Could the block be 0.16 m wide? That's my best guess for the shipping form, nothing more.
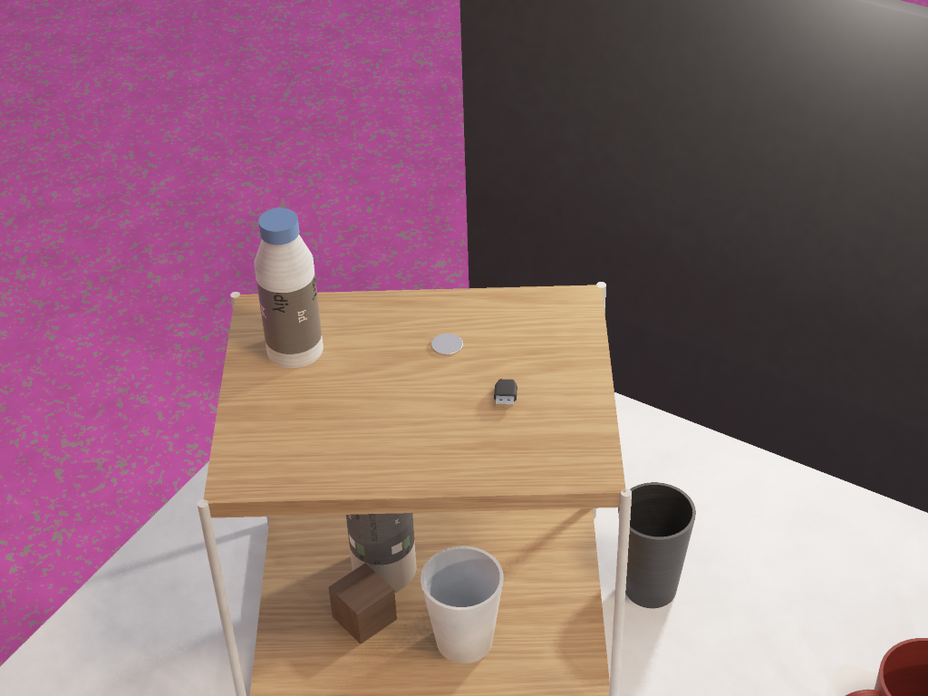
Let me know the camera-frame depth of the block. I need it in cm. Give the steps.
Real size ≈ 5.8 cm
Edge pixels: (337, 620), (389, 585)
Size in the image = √((389 - 337)² + (620 - 585)²) = 63 px
Focal length ≈ 1560 px
Distance = focal length × real size / size in the image = 1560 × 5.8 / 63 = 143.6 cm
